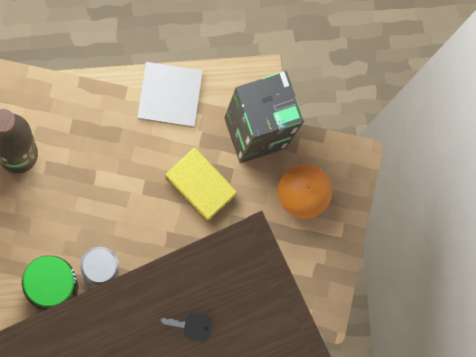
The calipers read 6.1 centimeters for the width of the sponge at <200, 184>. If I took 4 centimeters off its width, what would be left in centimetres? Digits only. 2.1
